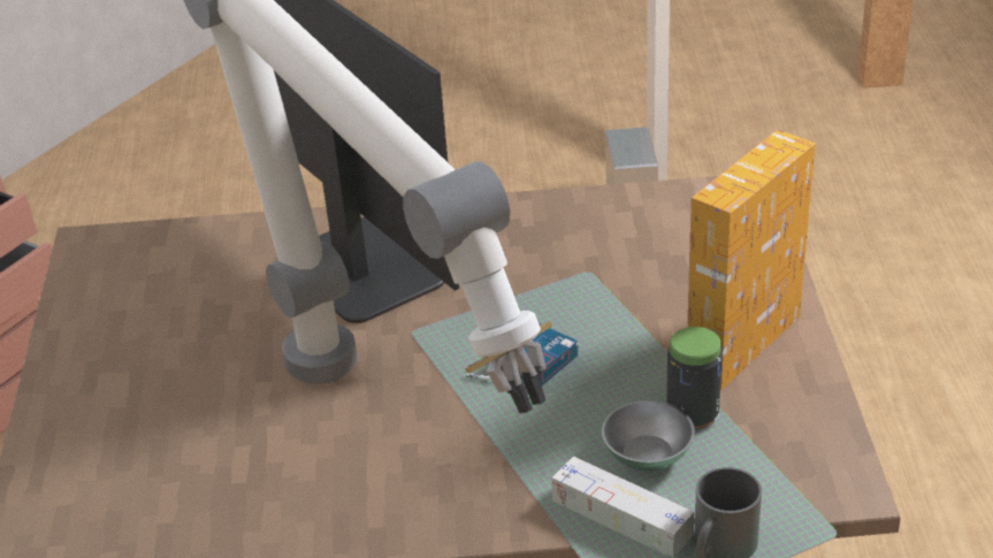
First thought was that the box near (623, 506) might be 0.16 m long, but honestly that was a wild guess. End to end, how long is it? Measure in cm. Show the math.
Distance ≈ 188.3 cm
Endpoints: (554, 475), (689, 538)
Size in the image = √((689 - 554)² + (538 - 475)²) = 149 px
Focal length ≈ 1570 px
True size = distance · size in the image / focal length = 188.3 · 149 / 1570 = 17.9 cm
